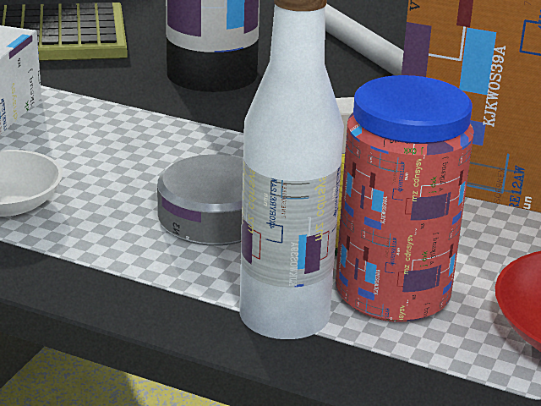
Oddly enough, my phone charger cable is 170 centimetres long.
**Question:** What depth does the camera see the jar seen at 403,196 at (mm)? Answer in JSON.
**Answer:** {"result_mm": 677}

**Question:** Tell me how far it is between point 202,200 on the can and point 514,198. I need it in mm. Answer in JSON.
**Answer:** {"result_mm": 250}

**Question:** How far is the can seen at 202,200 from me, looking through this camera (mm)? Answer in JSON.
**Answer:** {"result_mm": 792}

